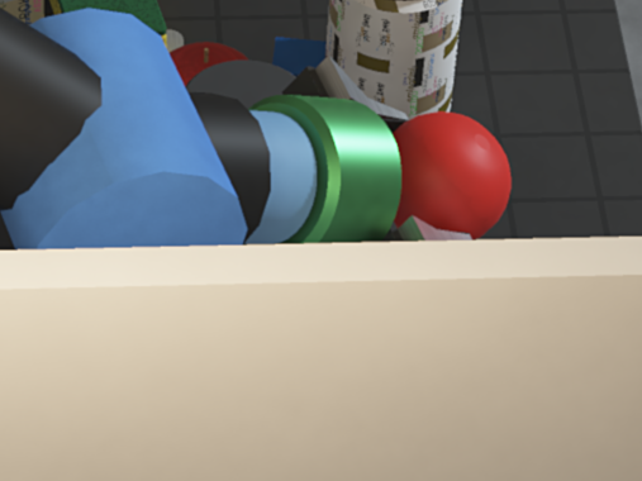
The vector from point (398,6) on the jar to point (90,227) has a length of 55.1 cm.
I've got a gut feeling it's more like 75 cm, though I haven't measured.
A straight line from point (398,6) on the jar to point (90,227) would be 55.1 cm long.
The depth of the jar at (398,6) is 180.6 cm.
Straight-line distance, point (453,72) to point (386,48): 7.7 cm.
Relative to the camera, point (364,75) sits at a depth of 185 cm.
